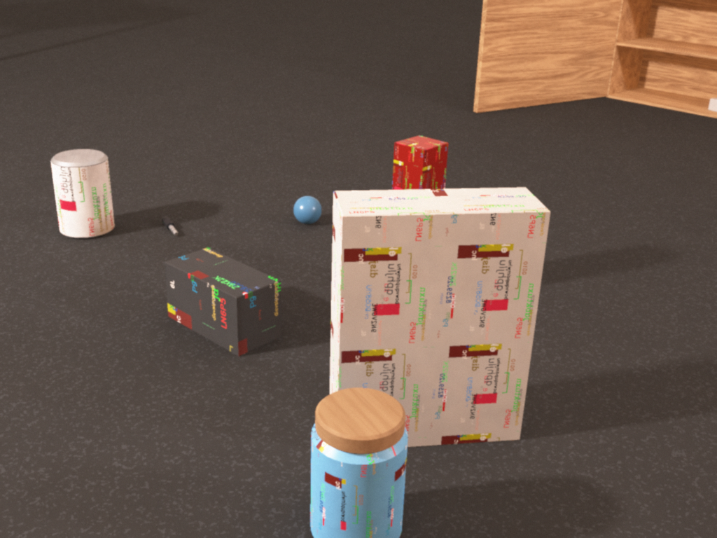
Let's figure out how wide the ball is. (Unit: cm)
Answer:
It measures about 4 cm.
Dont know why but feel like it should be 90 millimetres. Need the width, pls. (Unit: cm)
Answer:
I'd estimate 4 cm.
